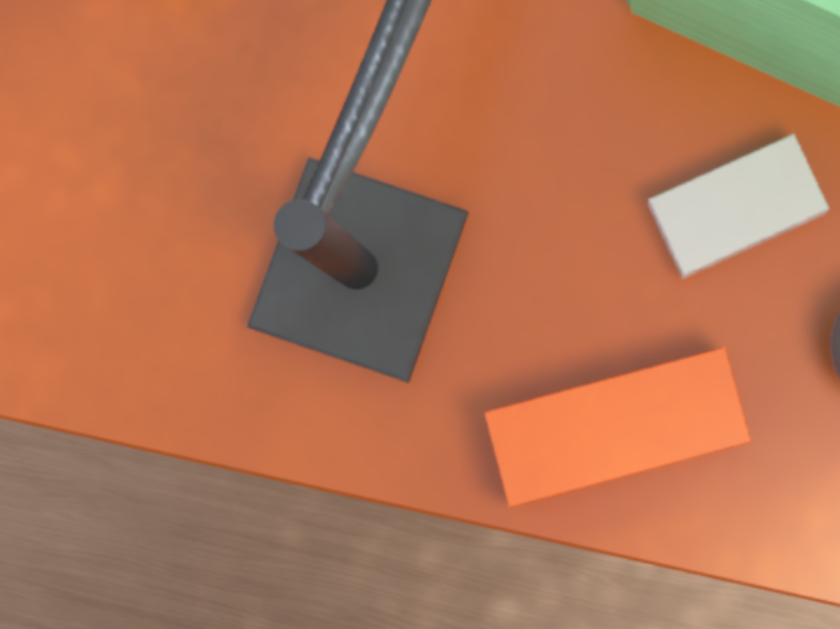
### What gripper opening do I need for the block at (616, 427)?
5.1 centimeters

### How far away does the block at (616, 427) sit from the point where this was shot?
115.7 centimeters

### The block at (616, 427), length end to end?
12.9 centimeters

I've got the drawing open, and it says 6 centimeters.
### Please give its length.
6 centimeters

